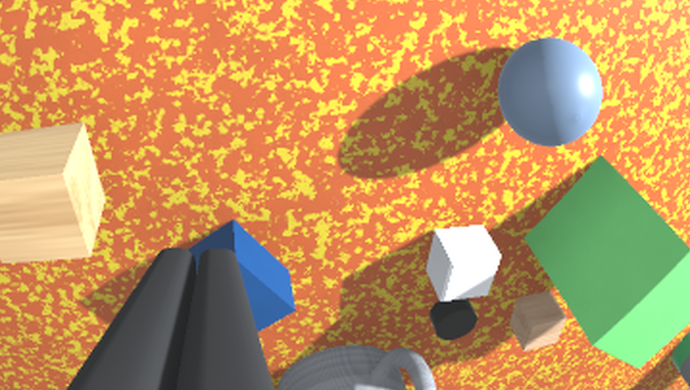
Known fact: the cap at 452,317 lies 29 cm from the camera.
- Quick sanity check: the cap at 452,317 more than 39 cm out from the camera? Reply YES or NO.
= NO
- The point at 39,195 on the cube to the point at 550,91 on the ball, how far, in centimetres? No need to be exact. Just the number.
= 18
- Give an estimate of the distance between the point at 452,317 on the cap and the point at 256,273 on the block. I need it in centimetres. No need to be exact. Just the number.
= 12
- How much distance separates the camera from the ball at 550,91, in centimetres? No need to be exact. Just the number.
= 19
